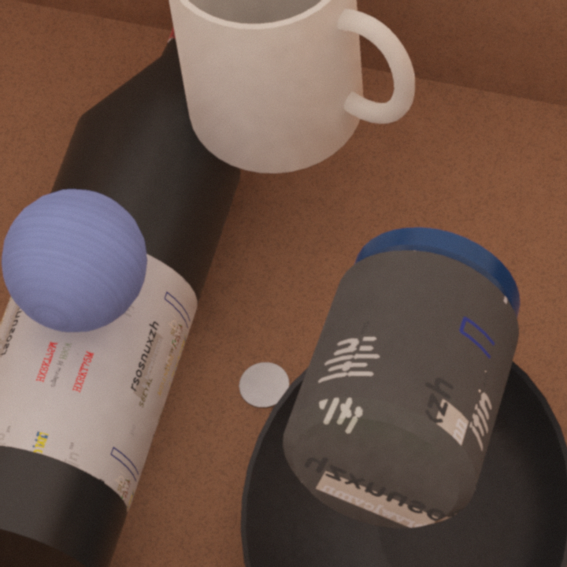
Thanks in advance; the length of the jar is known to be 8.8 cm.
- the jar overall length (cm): 8.8
